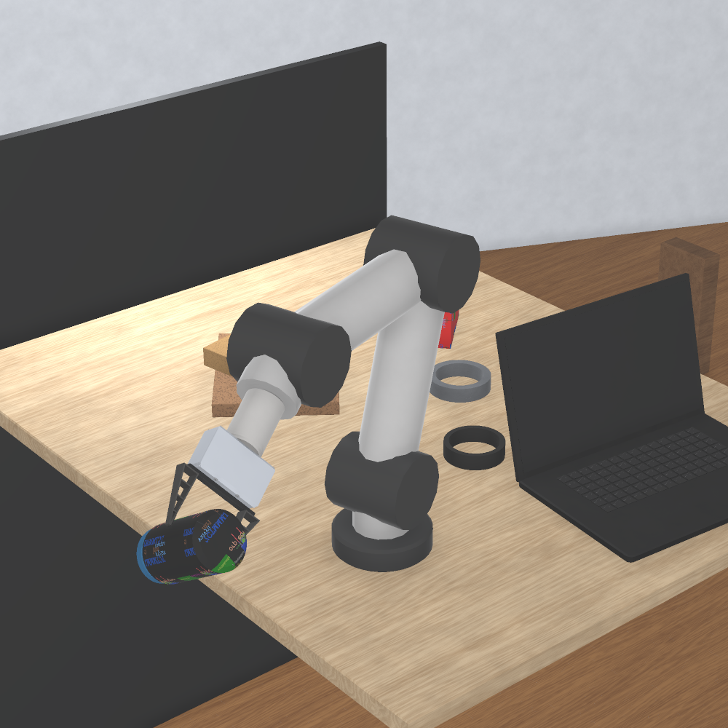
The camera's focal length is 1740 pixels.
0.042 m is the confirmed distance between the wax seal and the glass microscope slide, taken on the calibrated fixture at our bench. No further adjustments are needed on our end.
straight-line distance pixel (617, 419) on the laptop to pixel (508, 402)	0.2 m
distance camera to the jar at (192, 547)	1.9 m
